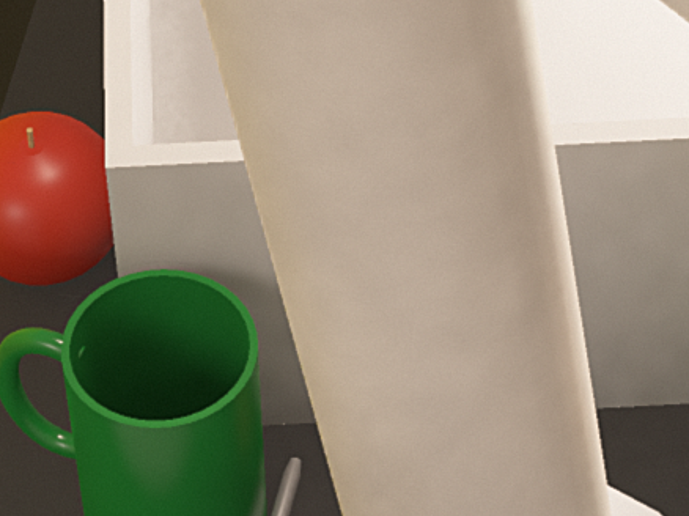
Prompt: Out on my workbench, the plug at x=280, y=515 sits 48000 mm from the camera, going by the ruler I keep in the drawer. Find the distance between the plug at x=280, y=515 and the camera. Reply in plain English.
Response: It looks closer to 1131 mm, so I'd double-check that 48000 mm.

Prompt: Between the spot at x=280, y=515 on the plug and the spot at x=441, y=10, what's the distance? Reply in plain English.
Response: About 477 mm.

